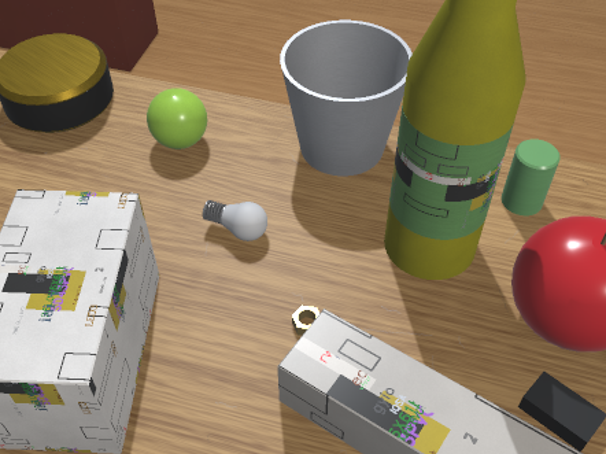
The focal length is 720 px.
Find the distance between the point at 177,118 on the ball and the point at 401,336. ~21.6 centimeters
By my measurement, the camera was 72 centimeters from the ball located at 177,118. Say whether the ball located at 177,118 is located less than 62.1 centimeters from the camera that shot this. no
